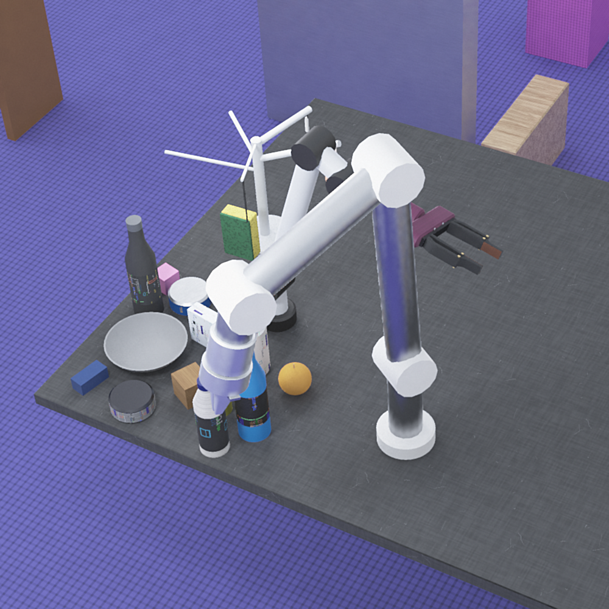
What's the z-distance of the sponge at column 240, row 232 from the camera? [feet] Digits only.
9.9
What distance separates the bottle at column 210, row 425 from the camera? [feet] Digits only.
8.8
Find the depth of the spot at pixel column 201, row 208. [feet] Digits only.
14.3
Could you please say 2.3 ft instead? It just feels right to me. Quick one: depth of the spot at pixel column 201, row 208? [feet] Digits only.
14.3
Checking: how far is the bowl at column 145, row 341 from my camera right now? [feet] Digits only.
9.7
